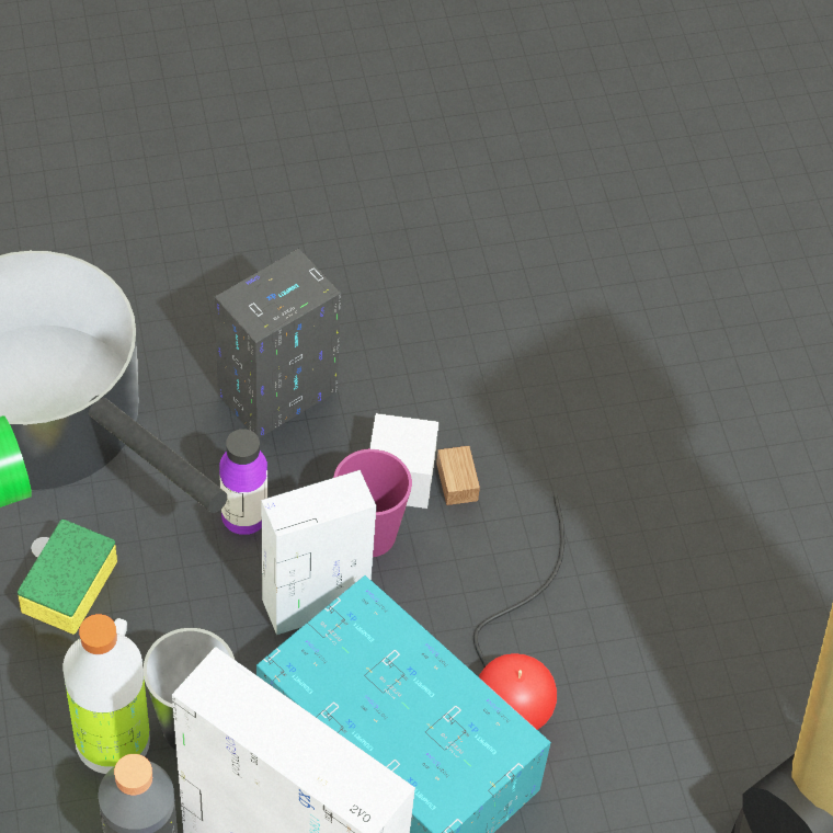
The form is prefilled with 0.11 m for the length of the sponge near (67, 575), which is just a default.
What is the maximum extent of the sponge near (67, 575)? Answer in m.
0.09
